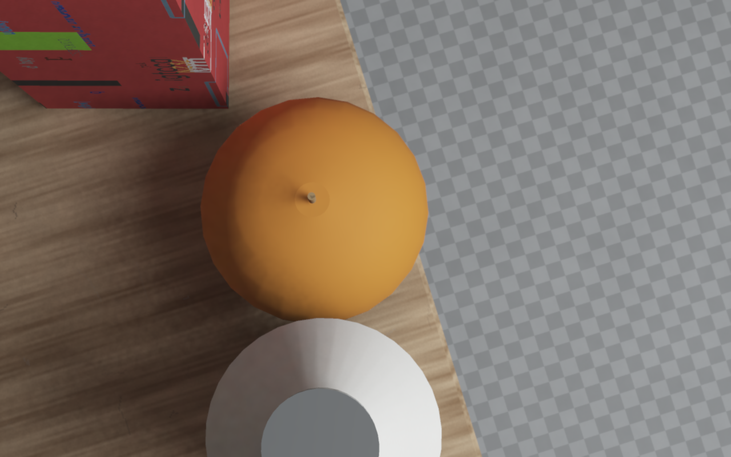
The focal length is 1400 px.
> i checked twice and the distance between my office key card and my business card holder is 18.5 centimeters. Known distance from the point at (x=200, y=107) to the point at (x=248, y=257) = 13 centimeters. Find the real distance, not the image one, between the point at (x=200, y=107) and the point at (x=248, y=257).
Using the given value, 13 centimeters.
